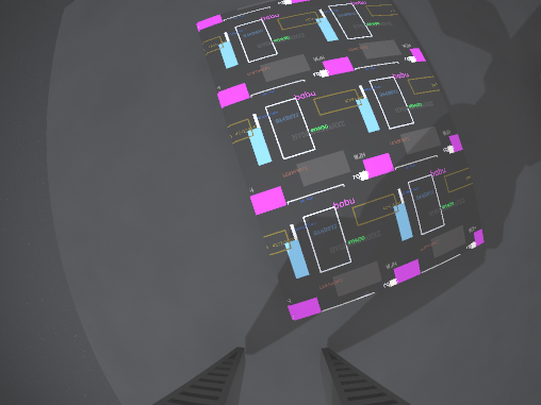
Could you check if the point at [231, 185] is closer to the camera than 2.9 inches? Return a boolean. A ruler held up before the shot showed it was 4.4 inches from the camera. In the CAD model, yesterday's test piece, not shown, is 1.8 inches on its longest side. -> False
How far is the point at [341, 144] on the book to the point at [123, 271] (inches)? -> Approx. 4.8 inches
